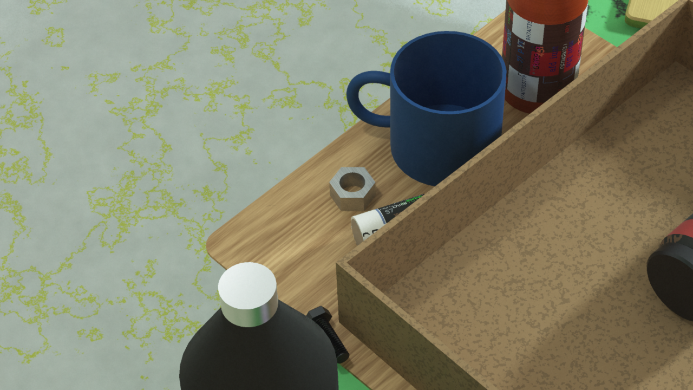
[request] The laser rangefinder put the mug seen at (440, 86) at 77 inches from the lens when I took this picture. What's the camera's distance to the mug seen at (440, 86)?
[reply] 77 inches.
